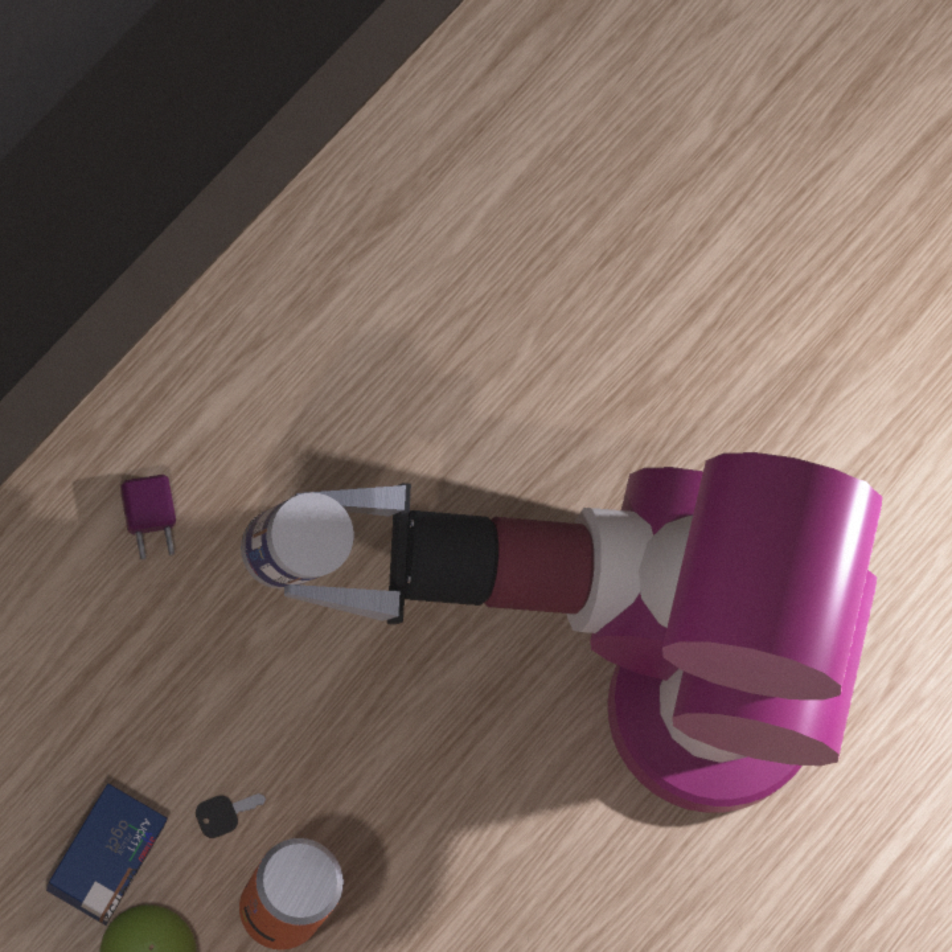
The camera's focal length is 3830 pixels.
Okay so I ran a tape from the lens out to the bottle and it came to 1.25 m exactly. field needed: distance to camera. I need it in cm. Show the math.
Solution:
Depth = 125.0 cm (given)
Answer: 125.0 cm
